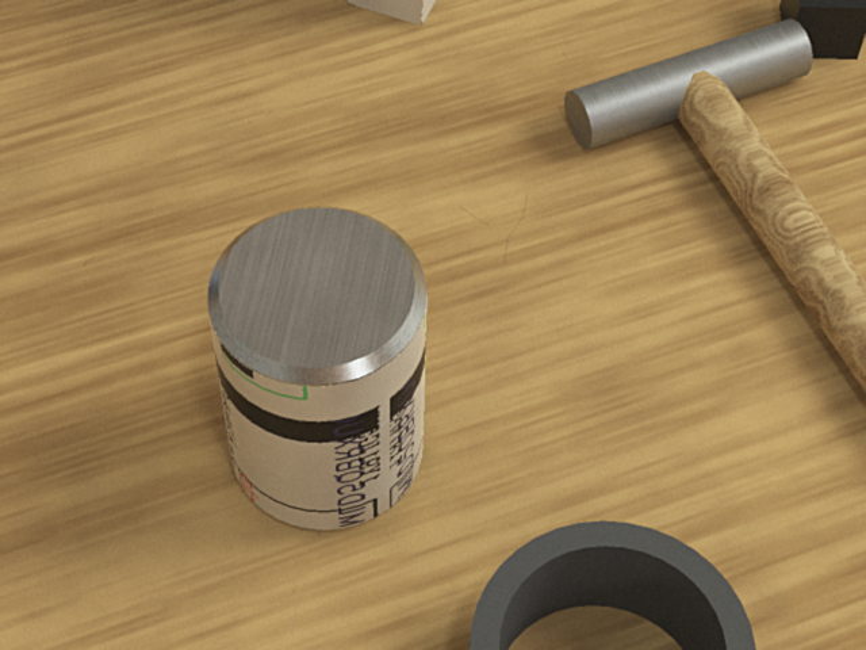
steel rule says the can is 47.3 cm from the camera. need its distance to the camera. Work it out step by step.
Depth = 47.3 cm (from the question)
Answer: 47.3 cm
